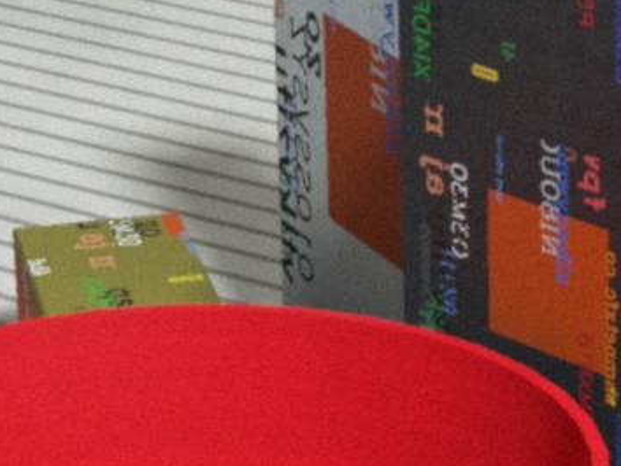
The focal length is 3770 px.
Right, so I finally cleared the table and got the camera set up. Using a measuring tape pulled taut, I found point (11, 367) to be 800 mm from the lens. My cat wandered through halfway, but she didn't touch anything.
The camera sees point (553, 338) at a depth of 782 mm.
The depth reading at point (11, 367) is 800 mm.
